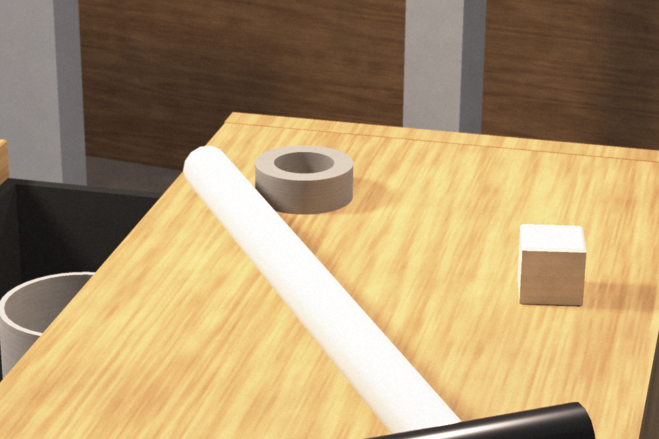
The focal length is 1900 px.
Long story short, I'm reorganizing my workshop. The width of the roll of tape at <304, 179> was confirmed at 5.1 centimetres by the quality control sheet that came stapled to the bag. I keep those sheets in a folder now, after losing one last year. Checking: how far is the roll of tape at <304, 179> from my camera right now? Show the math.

True size ≈ 5.1 cm (your figure)
Edge pixels: (255, 180), (352, 180)
Apparent size = 352 - 255 = 97 px
Distance from the camera = focal length × true size / apparent size = 1900 × 5.1 / 97 = 99.9 cm
